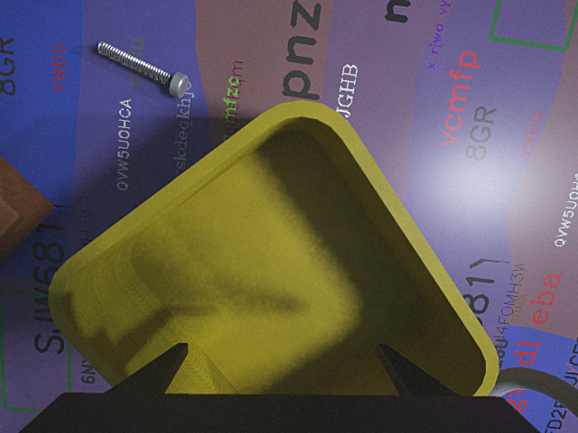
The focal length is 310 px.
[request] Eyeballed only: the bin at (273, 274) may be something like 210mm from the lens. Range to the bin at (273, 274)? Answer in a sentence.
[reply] The depth is 173mm.
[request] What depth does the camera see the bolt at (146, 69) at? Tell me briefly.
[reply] Approximately 146mm.
